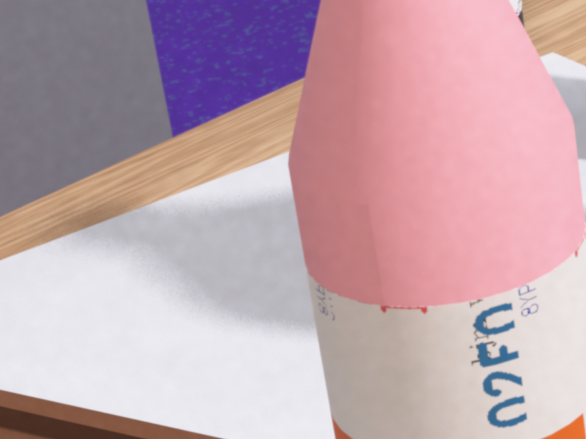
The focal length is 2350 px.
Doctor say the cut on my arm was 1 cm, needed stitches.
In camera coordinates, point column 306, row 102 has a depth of 48 cm.
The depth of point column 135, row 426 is 66.2 cm.
